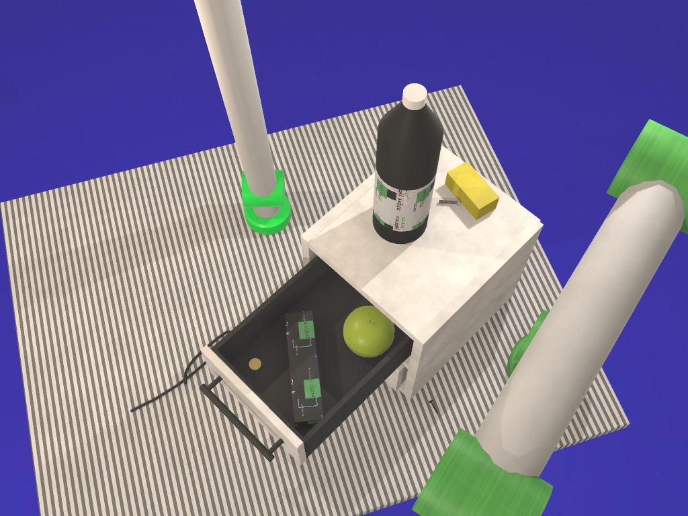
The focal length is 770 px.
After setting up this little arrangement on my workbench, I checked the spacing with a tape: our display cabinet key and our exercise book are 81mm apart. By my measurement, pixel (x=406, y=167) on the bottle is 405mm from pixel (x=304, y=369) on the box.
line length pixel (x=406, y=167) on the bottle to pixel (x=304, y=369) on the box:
405mm.
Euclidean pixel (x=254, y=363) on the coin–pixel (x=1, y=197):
1637mm.
